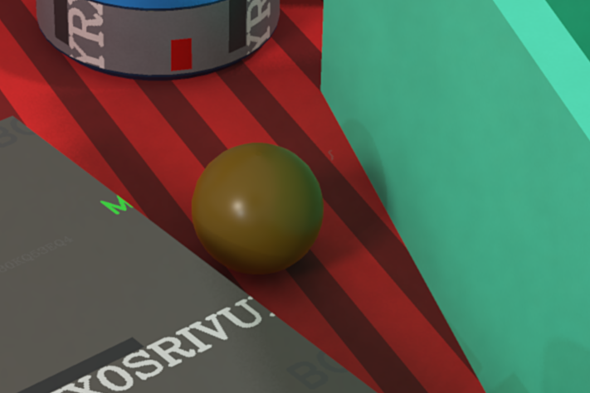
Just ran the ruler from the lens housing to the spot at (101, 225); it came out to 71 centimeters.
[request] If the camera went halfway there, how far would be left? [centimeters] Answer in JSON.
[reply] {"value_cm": 35.5}
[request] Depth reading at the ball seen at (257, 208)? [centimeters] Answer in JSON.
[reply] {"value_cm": 71.5}
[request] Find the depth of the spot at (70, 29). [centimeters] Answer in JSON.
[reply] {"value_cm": 82.5}
